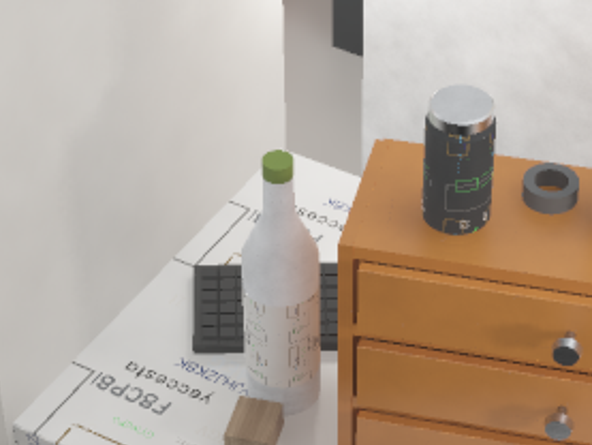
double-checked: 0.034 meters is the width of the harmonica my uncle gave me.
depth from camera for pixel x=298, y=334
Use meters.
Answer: 2.02 metres
